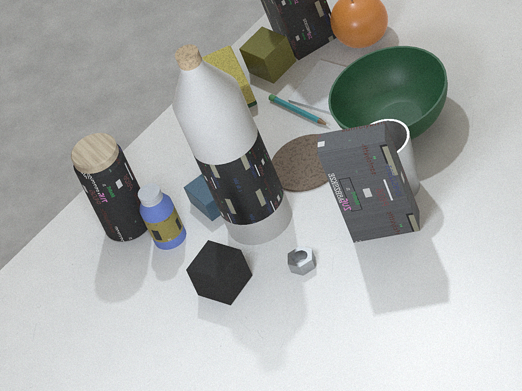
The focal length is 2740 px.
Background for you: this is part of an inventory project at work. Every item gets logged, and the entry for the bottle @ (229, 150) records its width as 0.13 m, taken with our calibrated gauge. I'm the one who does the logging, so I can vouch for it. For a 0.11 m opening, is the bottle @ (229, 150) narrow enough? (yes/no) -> no
